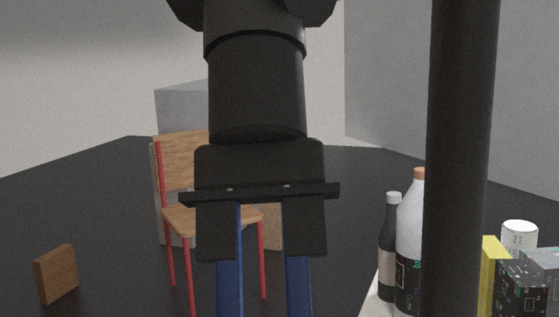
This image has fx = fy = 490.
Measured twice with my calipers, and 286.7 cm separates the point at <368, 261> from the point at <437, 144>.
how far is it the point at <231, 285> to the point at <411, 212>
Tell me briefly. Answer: Straight line: 74.1 cm.
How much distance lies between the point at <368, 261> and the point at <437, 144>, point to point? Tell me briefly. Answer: It's 286.7 cm, as stated.
